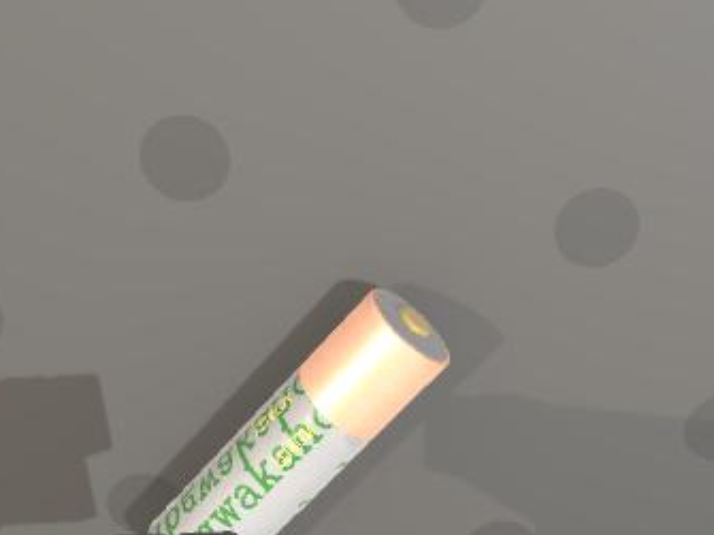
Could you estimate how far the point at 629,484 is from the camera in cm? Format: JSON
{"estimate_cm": 19}
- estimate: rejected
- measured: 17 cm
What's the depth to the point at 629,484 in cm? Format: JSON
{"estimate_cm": 17}
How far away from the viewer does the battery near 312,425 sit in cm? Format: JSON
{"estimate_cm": 14}
